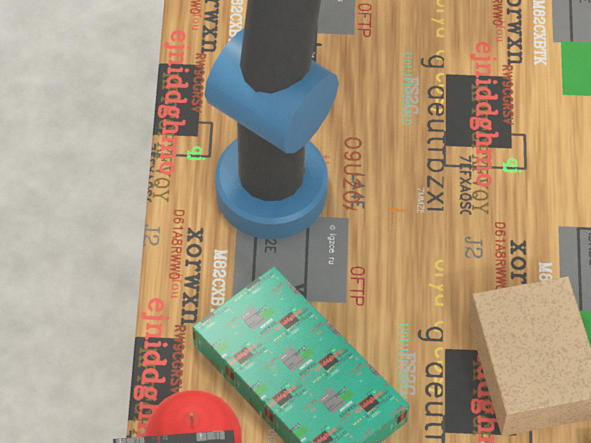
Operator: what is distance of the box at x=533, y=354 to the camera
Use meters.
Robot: 1.8 meters
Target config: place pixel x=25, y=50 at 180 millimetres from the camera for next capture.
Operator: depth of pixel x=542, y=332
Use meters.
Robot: 1.81 meters
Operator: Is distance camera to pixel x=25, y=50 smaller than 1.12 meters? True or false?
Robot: false
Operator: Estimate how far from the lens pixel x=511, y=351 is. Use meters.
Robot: 1.81 meters
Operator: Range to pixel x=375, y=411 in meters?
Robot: 1.79 meters
